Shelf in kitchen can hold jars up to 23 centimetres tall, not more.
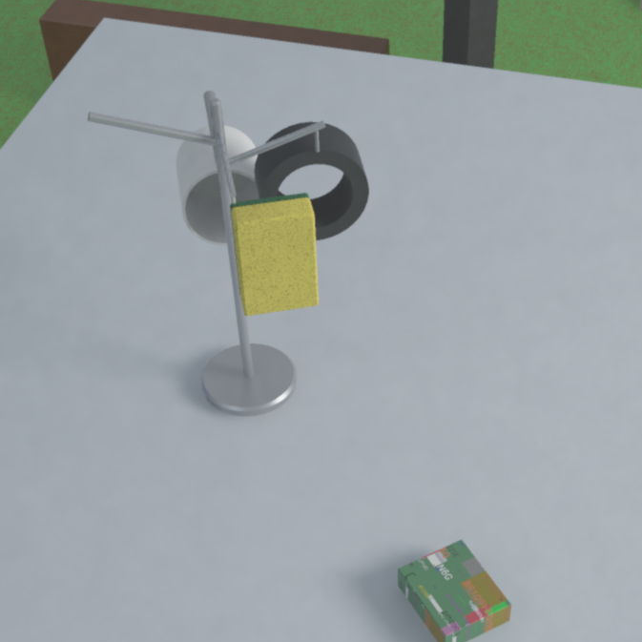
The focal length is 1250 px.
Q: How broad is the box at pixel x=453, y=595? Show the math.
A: Depth ≈ 117.5 cm
Edges: (421, 617), (486, 571)
Apparent size = √((486 − 421)² + (617 − 571)²) = 80 px
Actual size = depth × apparent size ÷ focal length = 117.5 × 80 ÷ 1250 = 7.5 cm
